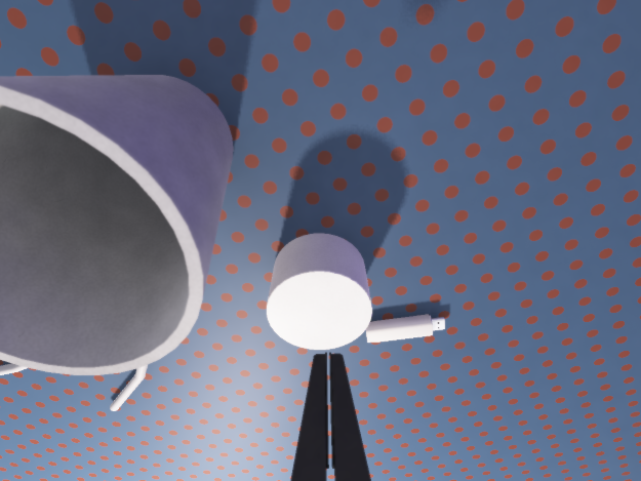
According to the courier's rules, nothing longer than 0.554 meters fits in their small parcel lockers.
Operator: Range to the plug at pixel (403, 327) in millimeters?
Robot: 192
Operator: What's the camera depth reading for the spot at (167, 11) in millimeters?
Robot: 124
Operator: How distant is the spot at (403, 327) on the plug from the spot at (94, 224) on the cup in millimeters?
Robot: 148
